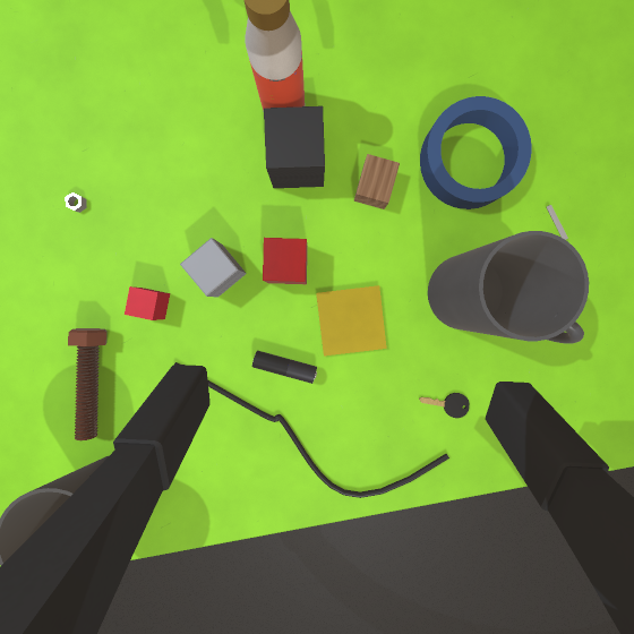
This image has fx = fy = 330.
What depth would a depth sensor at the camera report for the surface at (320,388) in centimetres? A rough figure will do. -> 36cm
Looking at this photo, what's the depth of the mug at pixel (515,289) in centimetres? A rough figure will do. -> 33cm
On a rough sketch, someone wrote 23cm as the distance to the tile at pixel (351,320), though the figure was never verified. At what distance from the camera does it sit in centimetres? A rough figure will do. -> 35cm
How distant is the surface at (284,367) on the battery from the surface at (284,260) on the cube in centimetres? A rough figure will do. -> 11cm
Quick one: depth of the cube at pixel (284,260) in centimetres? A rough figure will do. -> 31cm
